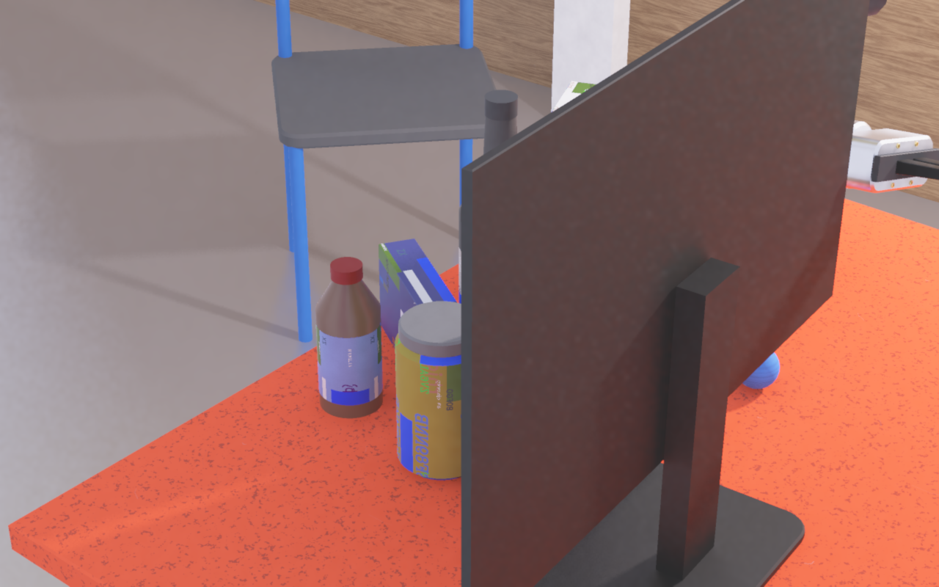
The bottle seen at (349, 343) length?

About 0.5 ft, I think.

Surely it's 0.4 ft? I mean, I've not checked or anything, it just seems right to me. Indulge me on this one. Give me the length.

Around 0.5 ft long.

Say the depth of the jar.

Maybe 4.9 ft.

